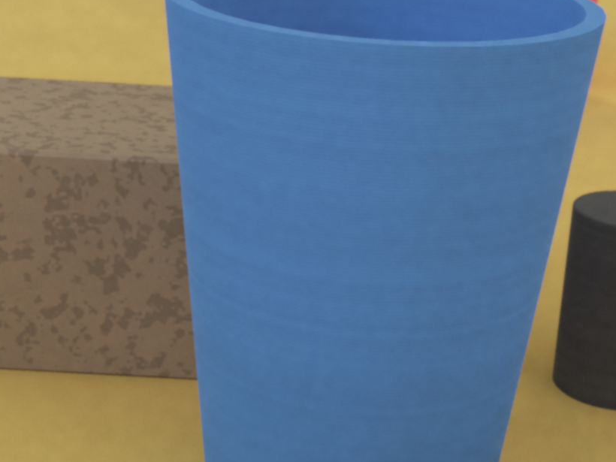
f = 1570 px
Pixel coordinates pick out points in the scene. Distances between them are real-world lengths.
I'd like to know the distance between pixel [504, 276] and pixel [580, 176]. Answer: 9.6 inches
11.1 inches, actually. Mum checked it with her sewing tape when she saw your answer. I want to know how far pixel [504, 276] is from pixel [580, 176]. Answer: 11.1 inches
